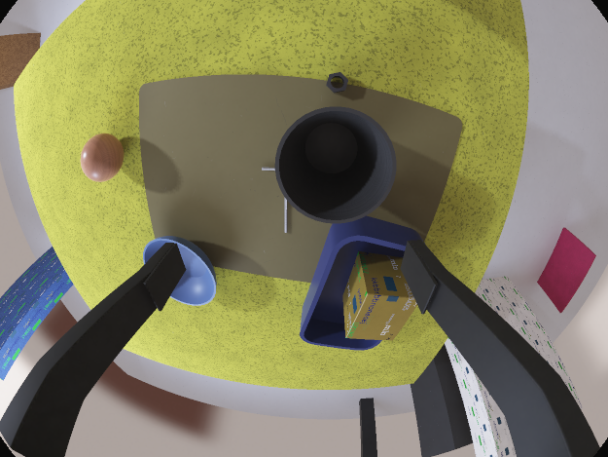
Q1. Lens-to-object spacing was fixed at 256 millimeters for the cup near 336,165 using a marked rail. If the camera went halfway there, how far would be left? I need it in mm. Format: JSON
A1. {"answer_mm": 128}

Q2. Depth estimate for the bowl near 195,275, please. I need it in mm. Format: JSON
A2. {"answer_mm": 362}

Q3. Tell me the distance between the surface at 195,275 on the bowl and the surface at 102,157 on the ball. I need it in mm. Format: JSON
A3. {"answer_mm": 245}

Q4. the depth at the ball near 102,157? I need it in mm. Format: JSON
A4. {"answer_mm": 210}

